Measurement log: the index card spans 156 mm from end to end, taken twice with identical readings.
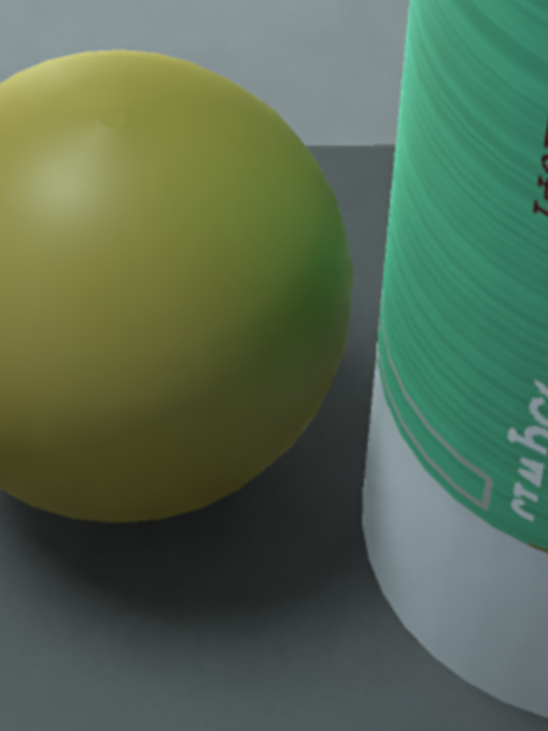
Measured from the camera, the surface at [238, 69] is 1157 mm away.
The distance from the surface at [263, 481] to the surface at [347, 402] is 21 mm.
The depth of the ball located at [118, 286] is 309 mm.
